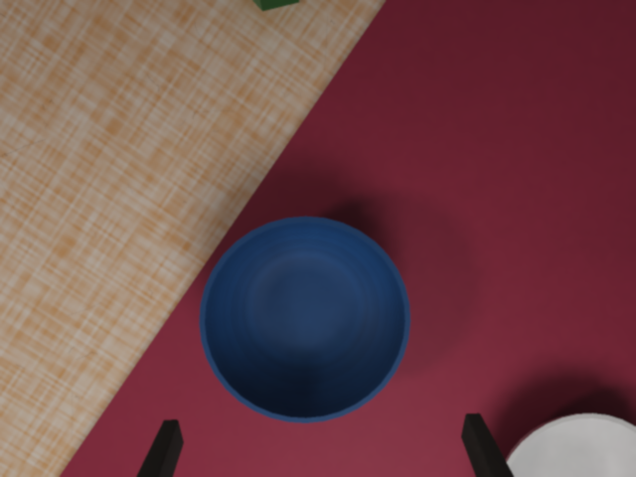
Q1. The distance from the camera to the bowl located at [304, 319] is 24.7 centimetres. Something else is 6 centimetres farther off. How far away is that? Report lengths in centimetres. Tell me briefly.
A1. It works out to 30.7 centimetres.

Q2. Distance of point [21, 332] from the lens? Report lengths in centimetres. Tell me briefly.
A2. The scene depth at point [21, 332] is 24.7 centimetres.

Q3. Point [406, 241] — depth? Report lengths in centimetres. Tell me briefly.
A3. The depth of point [406, 241] is 24.9 centimetres.

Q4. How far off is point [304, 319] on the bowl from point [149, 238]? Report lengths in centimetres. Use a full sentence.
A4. The vector from point [304, 319] on the bowl to point [149, 238] has a length of 10.7 centimetres.

